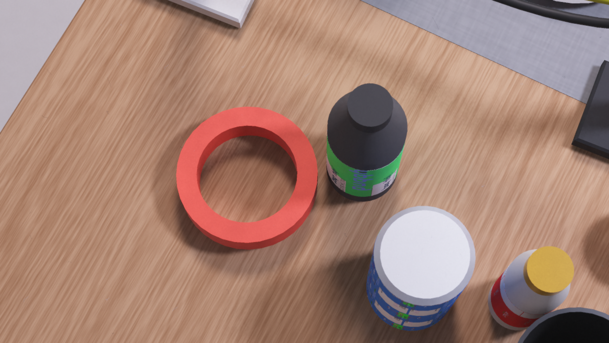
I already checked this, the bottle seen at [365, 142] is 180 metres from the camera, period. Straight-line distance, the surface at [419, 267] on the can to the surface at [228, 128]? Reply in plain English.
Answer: approx 0.209 metres
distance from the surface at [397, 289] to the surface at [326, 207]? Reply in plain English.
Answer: It's about 0.155 metres.
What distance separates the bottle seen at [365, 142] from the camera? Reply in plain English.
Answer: That 180 metres doesn't fit this picture. I'd estimate 0.732 metres.
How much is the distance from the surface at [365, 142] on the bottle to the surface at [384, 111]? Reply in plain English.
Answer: It comes to 0.031 metres.
